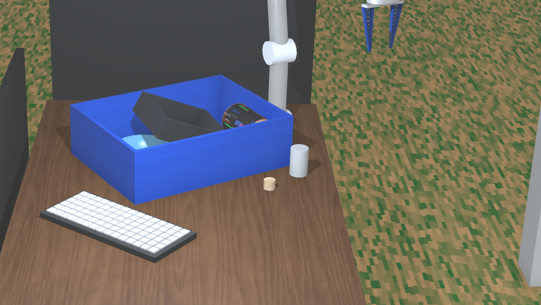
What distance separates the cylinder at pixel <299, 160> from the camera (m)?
2.62m.
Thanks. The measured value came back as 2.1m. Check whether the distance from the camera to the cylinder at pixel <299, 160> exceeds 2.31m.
No.
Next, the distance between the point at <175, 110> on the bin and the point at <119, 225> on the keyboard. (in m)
0.36m.
